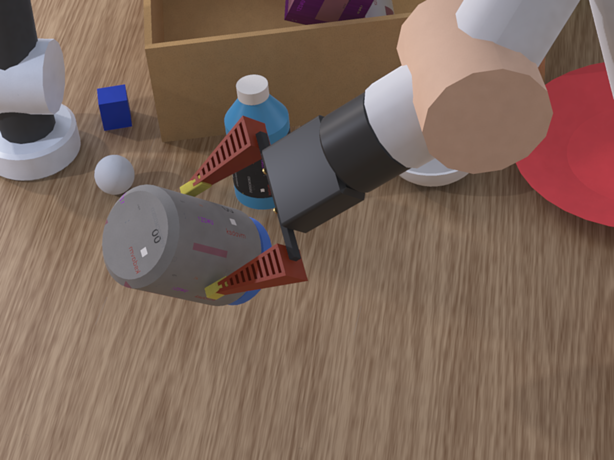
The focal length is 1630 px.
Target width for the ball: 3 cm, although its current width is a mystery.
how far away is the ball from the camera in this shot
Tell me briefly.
It's 161 cm away.
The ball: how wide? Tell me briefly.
Probably around 4 cm.
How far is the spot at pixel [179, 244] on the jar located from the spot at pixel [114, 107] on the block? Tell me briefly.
About 51 cm.
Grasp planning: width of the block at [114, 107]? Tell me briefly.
About 3 cm across.
